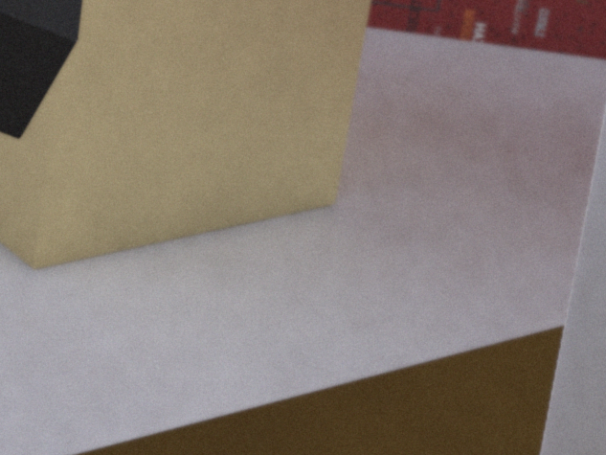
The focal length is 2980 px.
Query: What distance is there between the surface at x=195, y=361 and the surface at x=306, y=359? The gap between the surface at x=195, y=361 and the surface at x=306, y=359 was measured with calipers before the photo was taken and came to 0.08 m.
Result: In the real scene, the surface at x=195, y=361 and the surface at x=306, y=359 are separated by 0.08 m, point to point.
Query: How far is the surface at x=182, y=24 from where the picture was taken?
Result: The distance from the camera to the surface at x=182, y=24 is 2.09 m.
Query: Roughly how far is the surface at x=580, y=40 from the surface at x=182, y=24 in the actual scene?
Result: A string stretched from the surface at x=580, y=40 to the surface at x=182, y=24 would measure 0.61 m.
